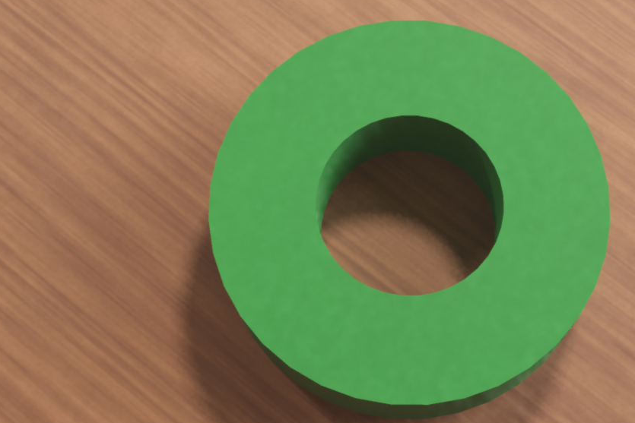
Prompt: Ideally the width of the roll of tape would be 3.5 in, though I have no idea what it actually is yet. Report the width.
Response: about 2.7 in

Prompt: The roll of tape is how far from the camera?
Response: about 8.7 in

